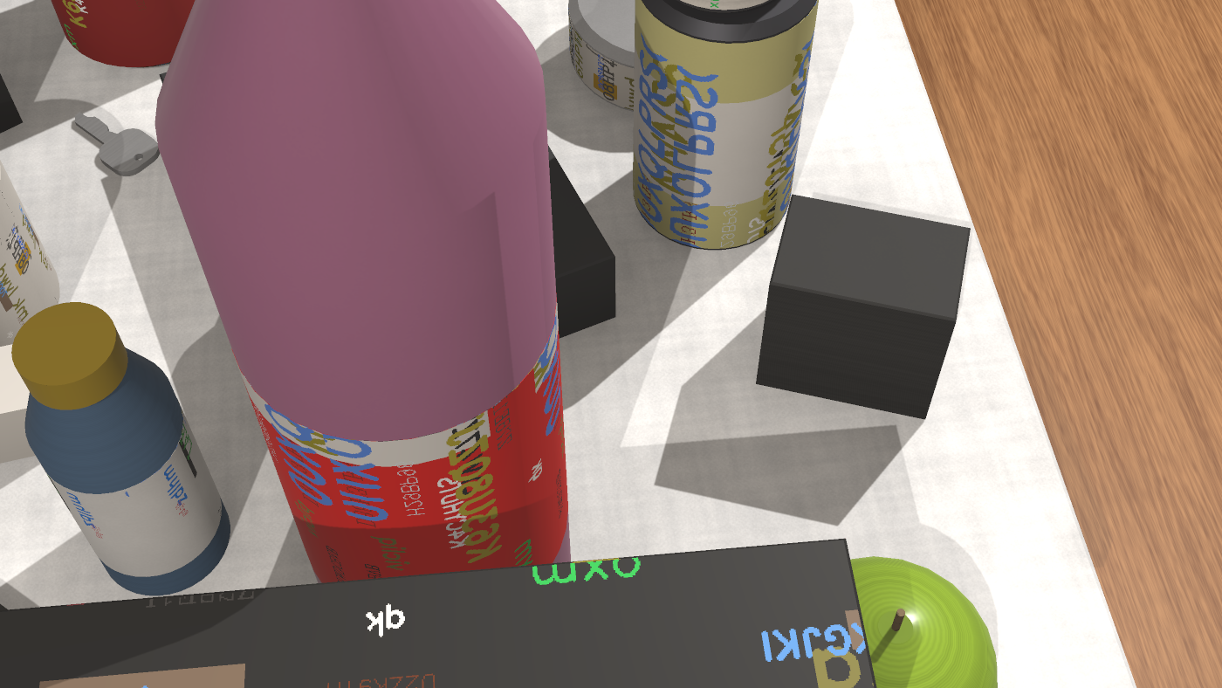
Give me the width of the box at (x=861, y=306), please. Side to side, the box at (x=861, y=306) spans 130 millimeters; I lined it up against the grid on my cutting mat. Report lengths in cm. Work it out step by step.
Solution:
Physical size: about 13.0 cm (from the question)
There's nothing to calculate: the width is 13.0 cm.
